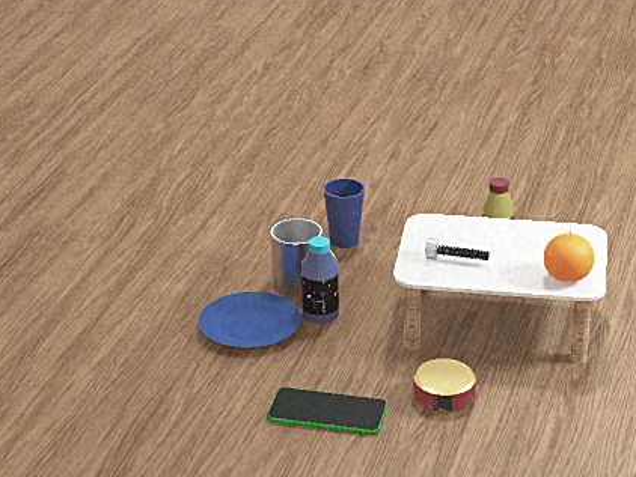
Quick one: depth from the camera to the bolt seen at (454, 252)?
Around 2.27 m.

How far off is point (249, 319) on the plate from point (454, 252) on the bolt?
0.33 m or so.

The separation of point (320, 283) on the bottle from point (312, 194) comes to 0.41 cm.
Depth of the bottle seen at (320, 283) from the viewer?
Approximately 2.33 m.

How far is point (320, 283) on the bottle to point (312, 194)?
I think there's been a mix-up: it looks like 0.41 m, not 0.41 cm.

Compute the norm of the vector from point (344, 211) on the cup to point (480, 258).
Around 0.32 m.

